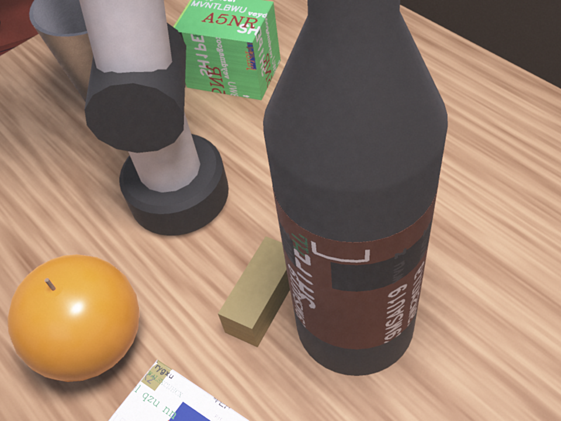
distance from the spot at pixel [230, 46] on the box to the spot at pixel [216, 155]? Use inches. 3.8 inches
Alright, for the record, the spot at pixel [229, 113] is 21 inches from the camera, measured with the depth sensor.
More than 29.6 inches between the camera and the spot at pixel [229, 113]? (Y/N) N
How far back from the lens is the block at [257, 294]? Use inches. 15.7 inches
